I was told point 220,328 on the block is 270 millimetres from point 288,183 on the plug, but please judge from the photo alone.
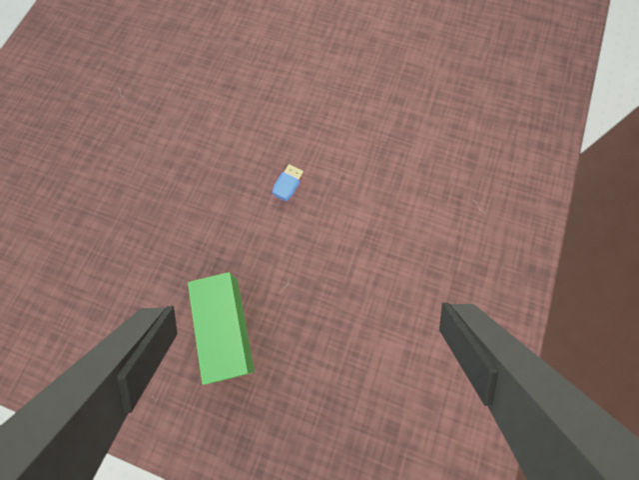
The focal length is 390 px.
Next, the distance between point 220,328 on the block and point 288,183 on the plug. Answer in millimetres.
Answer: Measured point to point, point 220,328 on the block and point 288,183 on the plug are 129 millimetres apart.
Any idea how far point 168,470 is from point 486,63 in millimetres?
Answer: The segment joining point 168,470 and point 486,63 has a length of 431 millimetres.
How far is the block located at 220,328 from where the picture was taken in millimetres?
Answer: In camera coordinates, the block located at 220,328 has a depth of 275 millimetres.
